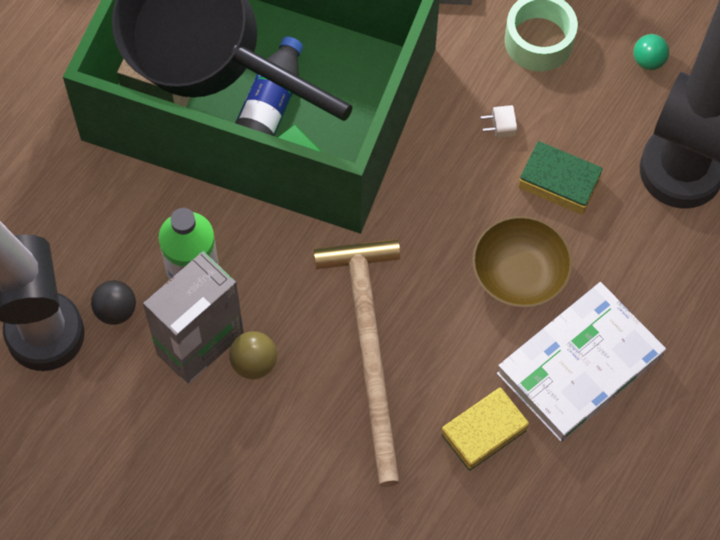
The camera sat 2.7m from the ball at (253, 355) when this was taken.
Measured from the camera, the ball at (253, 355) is 2.7m away.
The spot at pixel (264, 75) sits 2.7m from the camera.
